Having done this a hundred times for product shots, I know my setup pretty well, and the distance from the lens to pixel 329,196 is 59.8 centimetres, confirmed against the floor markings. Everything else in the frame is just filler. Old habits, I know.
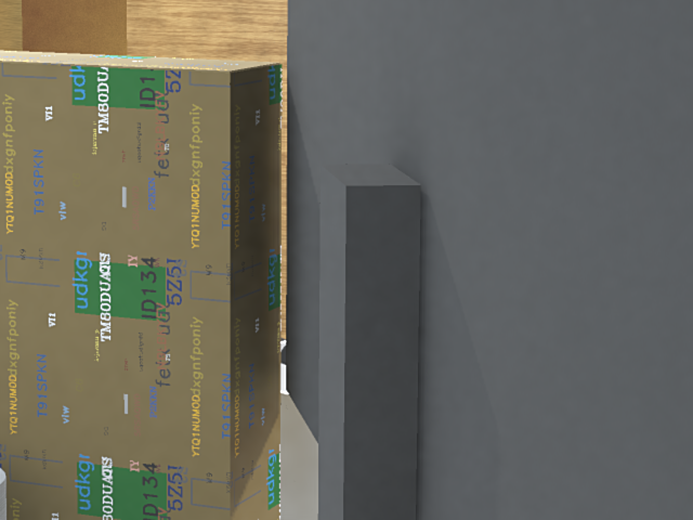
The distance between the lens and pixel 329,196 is 59.8 centimetres.
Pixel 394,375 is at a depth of 58.1 centimetres.
